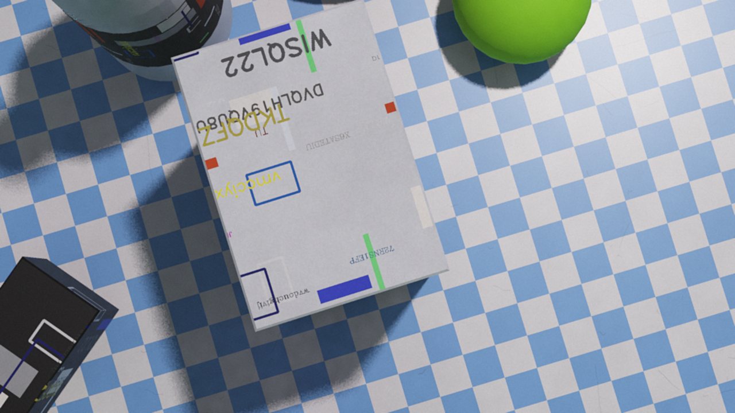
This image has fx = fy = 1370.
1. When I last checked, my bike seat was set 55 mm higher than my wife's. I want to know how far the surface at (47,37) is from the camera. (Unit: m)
0.622 m.
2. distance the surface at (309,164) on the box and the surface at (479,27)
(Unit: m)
0.152 m.
